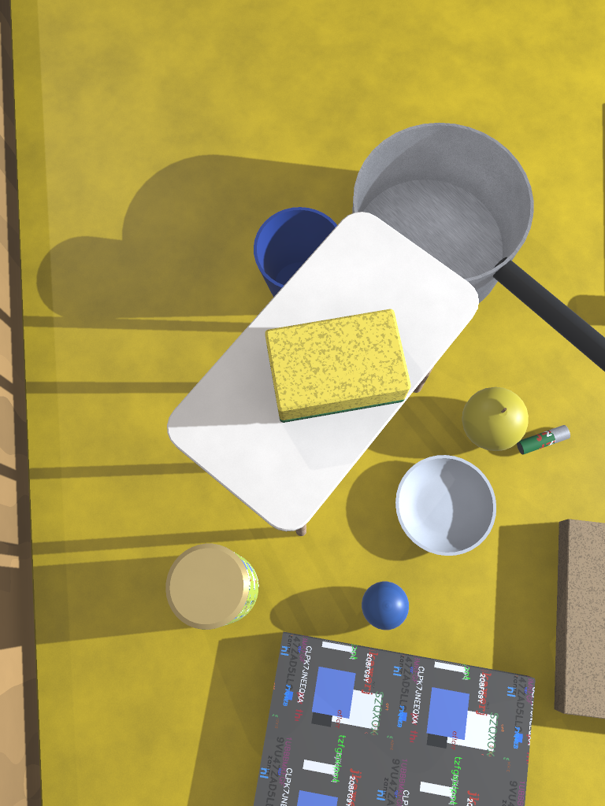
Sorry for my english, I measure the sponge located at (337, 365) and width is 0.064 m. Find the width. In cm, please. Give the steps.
Real size = 6.4 cm (from the question)
No estimate is needed, so the answer is 6.4 cm.
